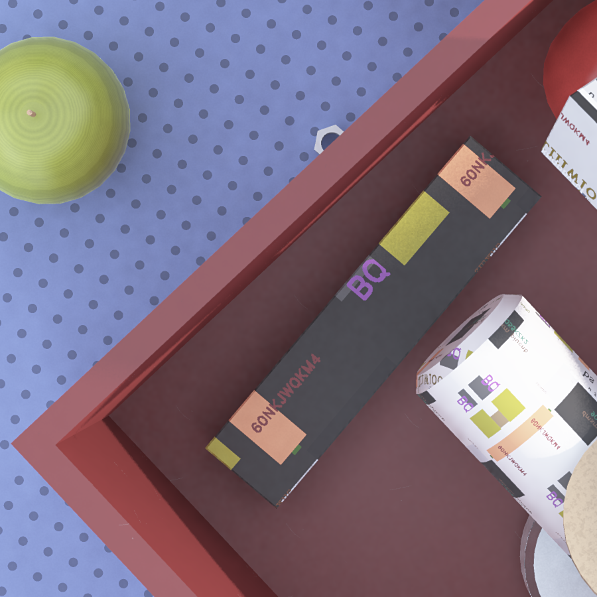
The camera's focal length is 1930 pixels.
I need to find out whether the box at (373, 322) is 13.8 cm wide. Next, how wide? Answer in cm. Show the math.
Distance from the camera ≈ 91.0 cm
Edges: (338, 292), (408, 352)
Size in pixels = √((408 - 338)² + (352 - 292)²) = 92 px
True size = distance from the camera × size in pixels / focal length = 91.0 × 92 / 1930 = 4.3 cm
